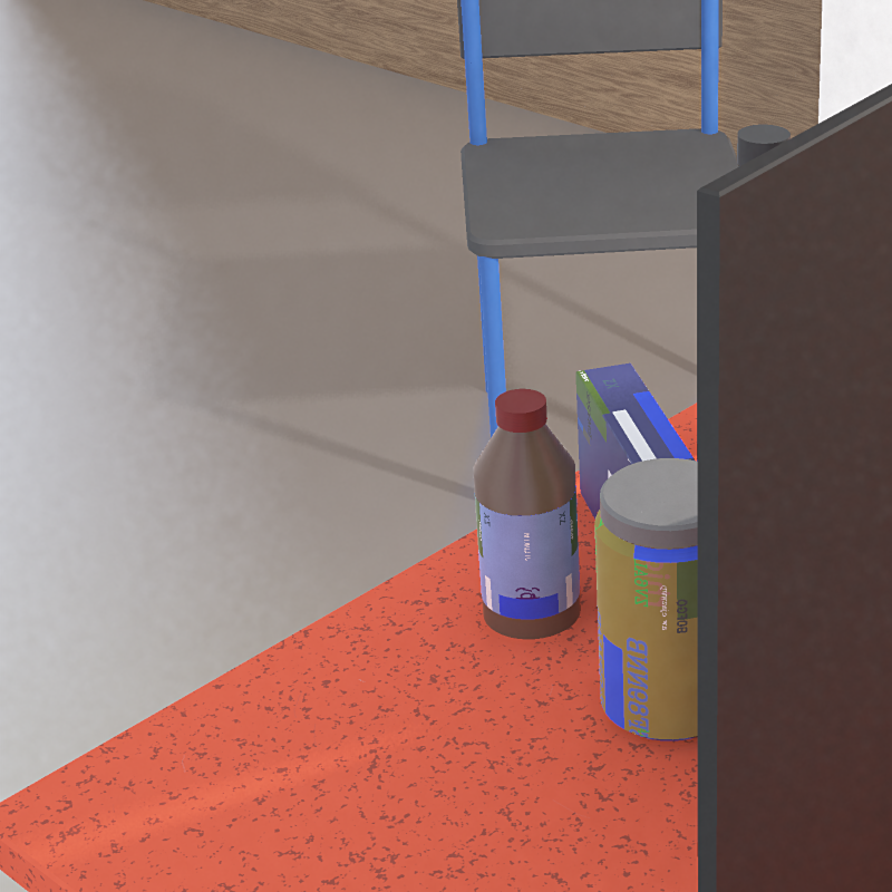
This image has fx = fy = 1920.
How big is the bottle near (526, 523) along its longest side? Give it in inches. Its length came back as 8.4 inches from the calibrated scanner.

8.4 inches.

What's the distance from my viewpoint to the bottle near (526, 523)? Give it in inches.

60.8 inches.

